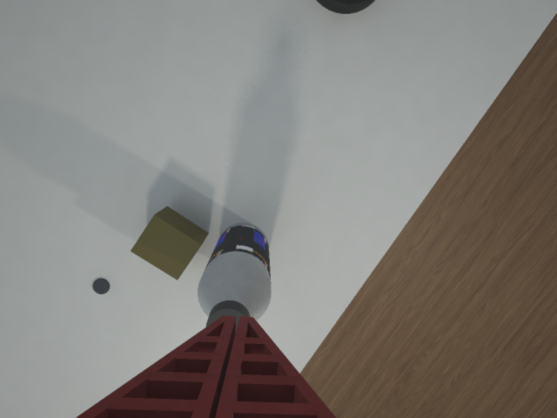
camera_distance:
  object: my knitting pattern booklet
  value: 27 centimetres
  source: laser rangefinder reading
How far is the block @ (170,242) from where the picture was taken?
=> 37.2 centimetres
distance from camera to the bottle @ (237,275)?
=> 27.7 centimetres
